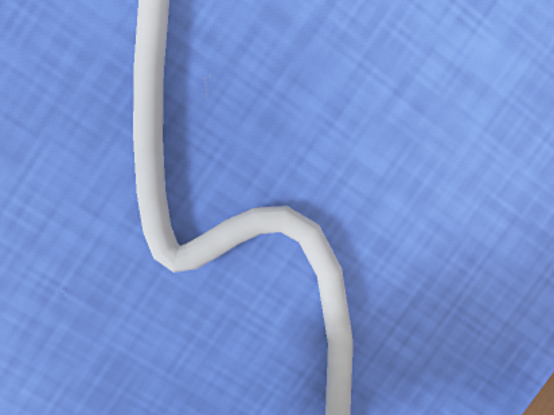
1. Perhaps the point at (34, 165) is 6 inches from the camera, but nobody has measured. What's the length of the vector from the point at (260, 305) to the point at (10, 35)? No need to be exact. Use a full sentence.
Between the point at (260, 305) and the point at (10, 35), the distance is 3 inches.
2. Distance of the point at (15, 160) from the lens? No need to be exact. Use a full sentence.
Along the camera's viewing axis, the point at (15, 160) is 5 inches out.
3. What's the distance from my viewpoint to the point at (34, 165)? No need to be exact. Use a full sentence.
The depth of the point at (34, 165) is 5 inches.
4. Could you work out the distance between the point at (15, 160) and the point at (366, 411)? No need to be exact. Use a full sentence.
From the point at (15, 160) to the point at (366, 411) it is 4 inches.
